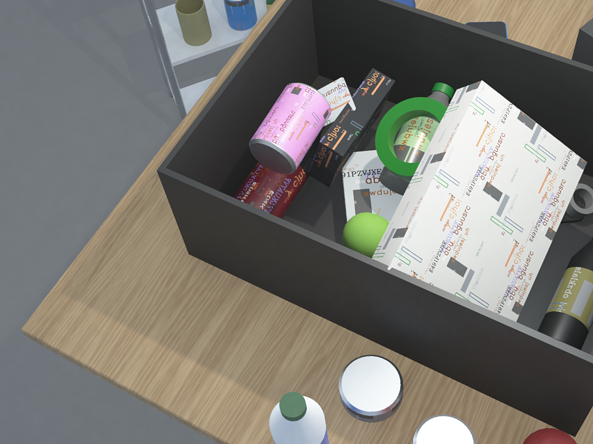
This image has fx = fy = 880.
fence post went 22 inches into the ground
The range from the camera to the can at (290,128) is 46.6 inches.
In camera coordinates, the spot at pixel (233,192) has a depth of 53.7 inches.
